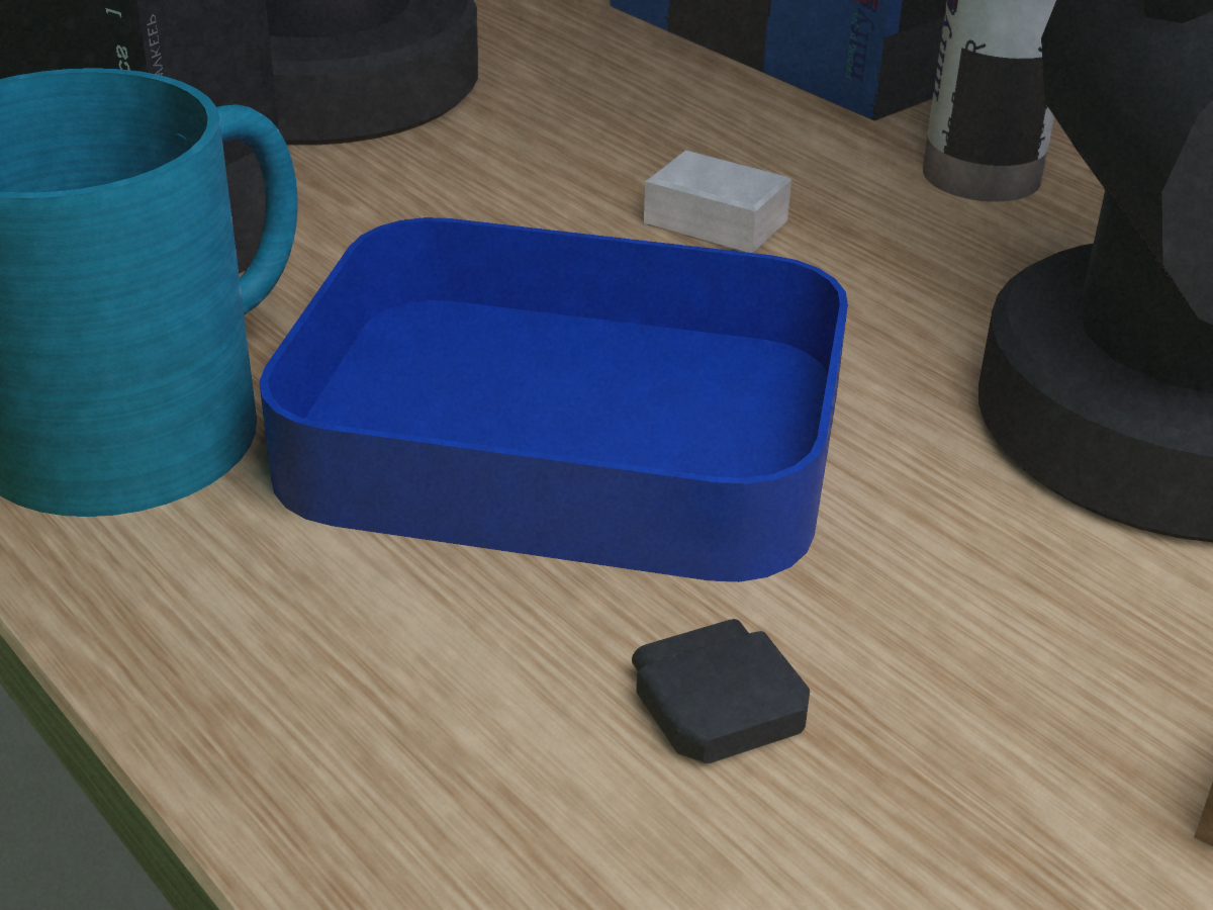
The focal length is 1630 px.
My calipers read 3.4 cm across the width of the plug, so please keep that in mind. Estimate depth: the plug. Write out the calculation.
Physical size ≈ 3.4 cm (your figure)
Endpoints: (649, 712), (792, 667)
Size in the image = √((792 − 649)² + (712 − 667)²) = 150 px
Distance from the camera = focal length × physical size ÷ size in the image = 1630 × 3.4 ÷ 150 = 36.9 cm
